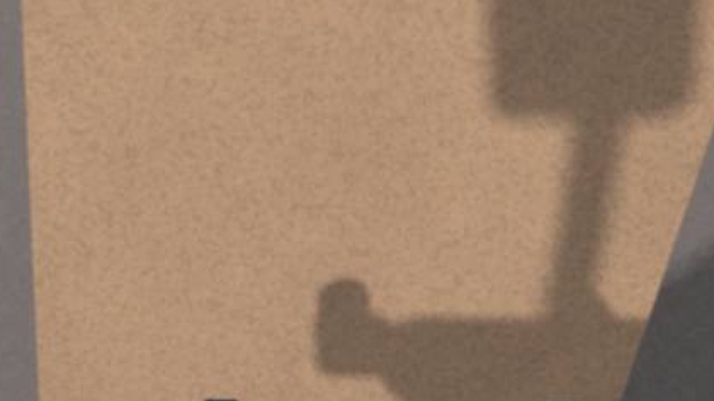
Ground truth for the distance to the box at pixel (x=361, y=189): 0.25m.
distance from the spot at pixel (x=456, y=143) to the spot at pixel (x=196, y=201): 0.08m
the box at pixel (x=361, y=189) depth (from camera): 0.25m
